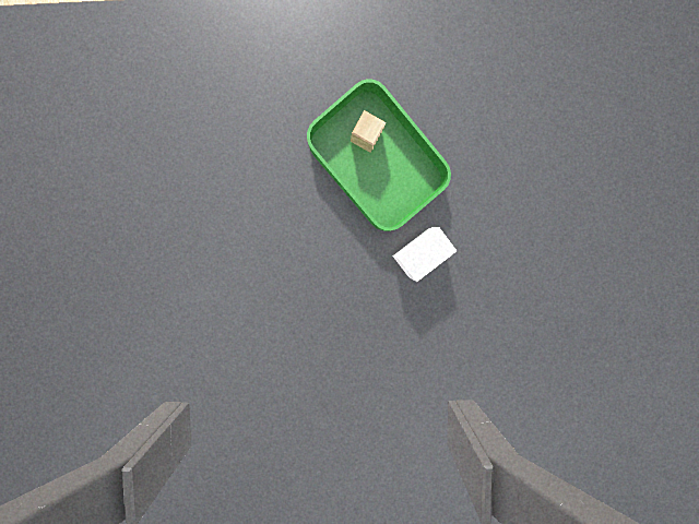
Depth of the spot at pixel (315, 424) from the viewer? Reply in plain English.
I'd say 405 millimetres.
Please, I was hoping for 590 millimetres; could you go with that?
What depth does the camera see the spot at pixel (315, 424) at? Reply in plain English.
Around 405 millimetres.
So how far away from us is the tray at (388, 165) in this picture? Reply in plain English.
Somewhere near 387 millimetres.
